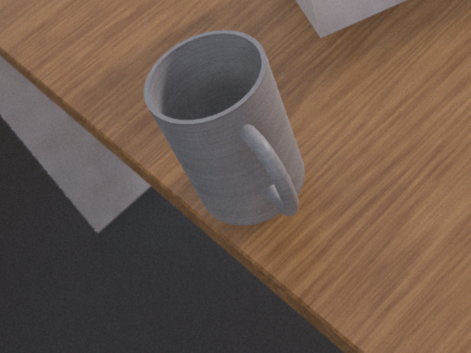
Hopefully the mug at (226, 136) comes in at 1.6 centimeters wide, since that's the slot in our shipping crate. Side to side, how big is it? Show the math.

Distance from the camera ≈ 41.3 cm
Endpoints: (173, 150), (285, 111)
Apparent size = √((285 - 173)² + (150 - 111)²) = 119 px
Focal length ≈ 670 px
True size = distance from the camera × apparent size / focal length = 41.3 × 119 / 670 = 7.3 cm
